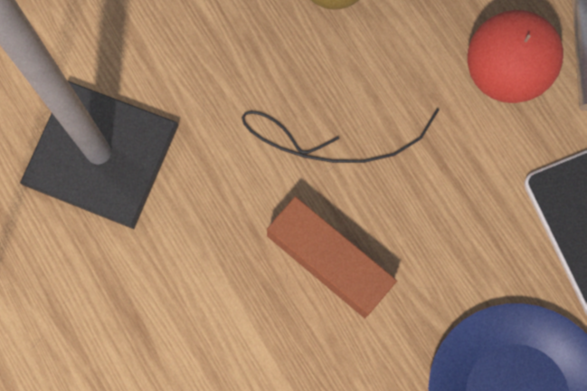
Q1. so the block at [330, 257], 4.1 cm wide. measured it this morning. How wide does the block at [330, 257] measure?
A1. 4.1 cm.

